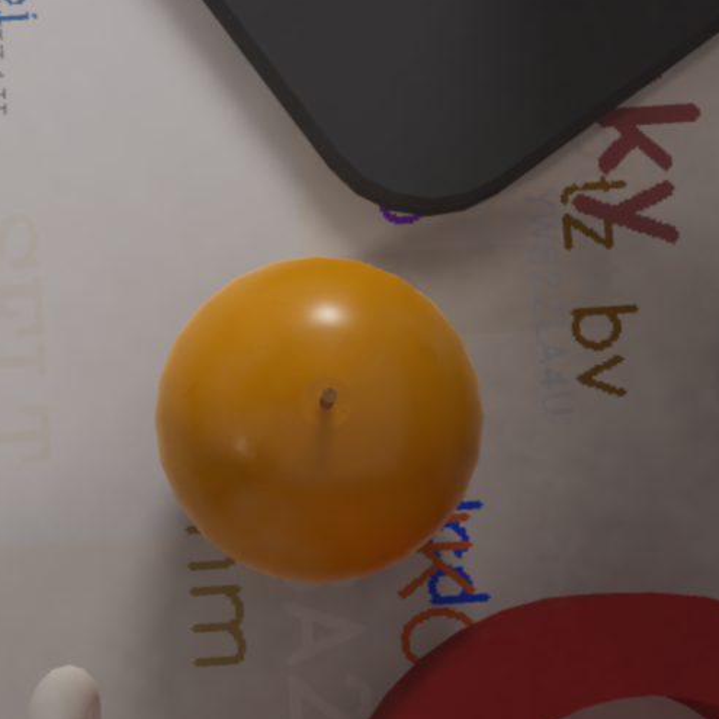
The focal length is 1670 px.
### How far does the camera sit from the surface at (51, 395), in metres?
0.347 meters

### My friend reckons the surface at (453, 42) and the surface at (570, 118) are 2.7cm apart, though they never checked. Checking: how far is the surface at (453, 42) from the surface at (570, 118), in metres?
0.029 meters

